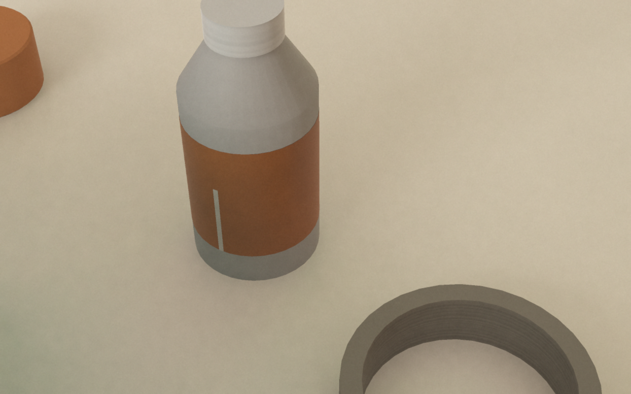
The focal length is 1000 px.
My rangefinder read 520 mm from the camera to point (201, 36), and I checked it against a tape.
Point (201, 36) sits 520 mm from the camera.
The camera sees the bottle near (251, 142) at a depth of 348 mm.
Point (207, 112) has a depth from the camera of 345 mm.
